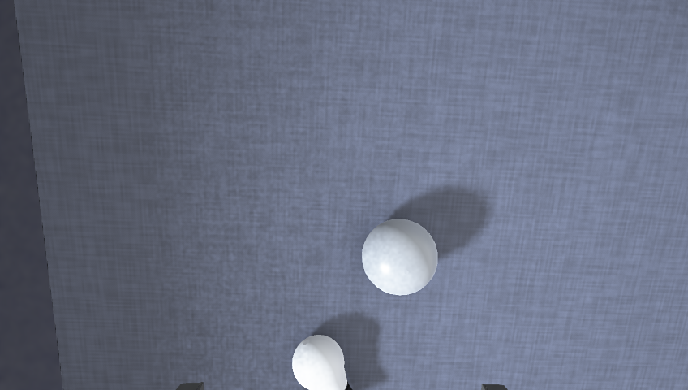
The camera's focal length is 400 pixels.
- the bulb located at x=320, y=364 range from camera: 12.1 in
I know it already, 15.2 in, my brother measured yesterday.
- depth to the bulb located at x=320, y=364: 15.2 in
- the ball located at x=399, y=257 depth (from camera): 13.5 in
